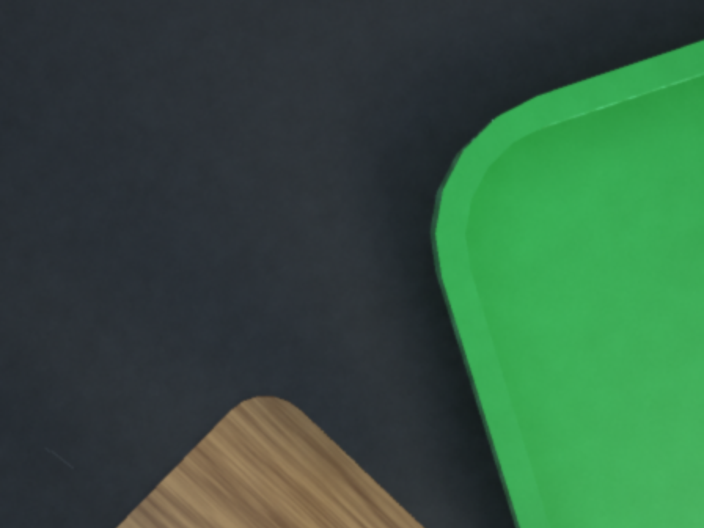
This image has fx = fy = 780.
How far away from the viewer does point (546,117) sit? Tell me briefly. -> 15cm or so.
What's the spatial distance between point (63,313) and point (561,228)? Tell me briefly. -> Roughly 10.7cm.
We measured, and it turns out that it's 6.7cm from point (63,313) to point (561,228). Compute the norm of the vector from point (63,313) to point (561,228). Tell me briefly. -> It comes to 6.7cm.
